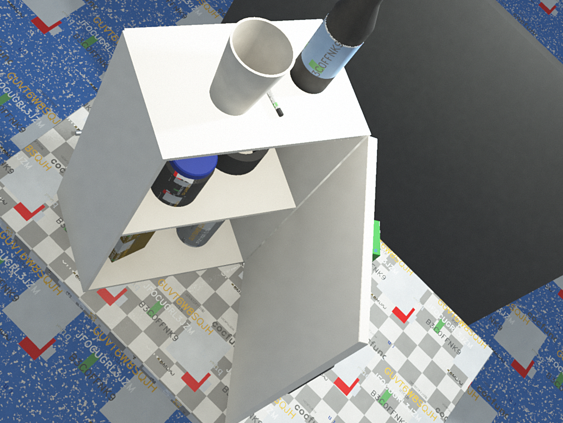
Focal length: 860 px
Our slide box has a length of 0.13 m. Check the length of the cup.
About 0.13 m.
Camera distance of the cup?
About 1.134 m.
